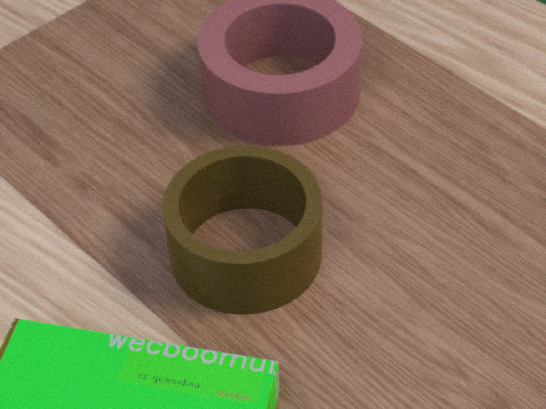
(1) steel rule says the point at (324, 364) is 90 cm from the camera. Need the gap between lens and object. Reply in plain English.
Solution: The range from the camera to the point at (324, 364) is 90 cm.
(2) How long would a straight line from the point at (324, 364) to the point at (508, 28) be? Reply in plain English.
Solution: Taking depth into account, the point at (324, 364) and the point at (508, 28) are 46 cm apart.
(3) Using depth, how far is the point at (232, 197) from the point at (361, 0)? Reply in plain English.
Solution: Measured point to point, the point at (232, 197) and the point at (361, 0) are 33 cm apart.
